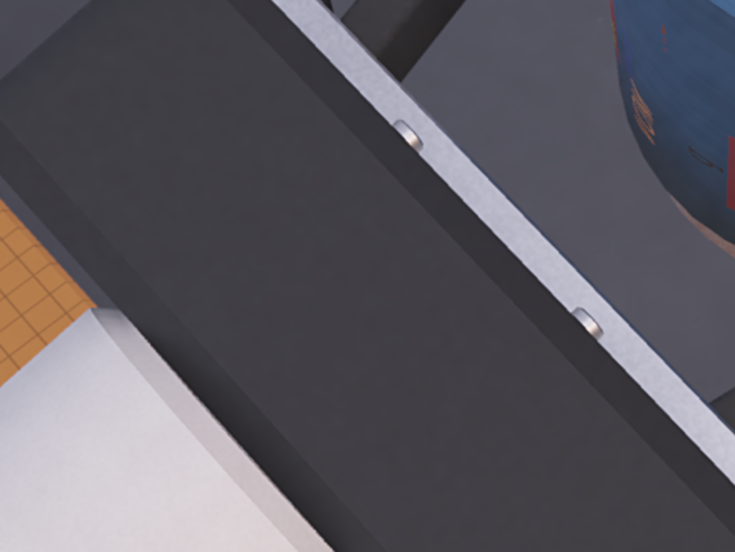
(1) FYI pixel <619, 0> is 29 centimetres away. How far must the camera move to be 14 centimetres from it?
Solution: 15 centimetres.
